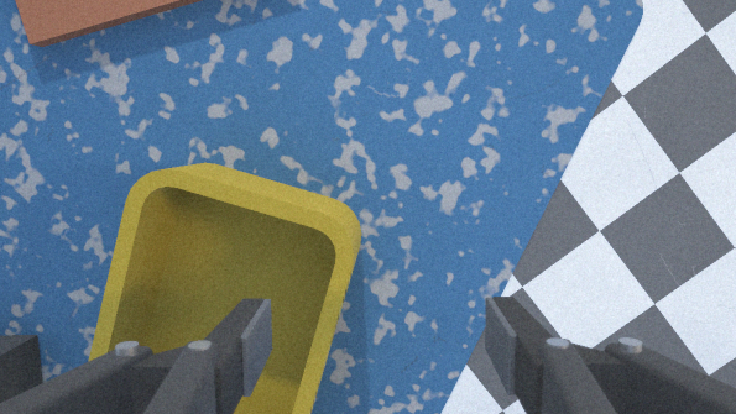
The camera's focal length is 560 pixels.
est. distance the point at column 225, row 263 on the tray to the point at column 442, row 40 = 11.4cm
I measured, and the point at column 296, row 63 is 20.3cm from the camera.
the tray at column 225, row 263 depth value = 21.1cm
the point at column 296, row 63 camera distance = 20.3cm
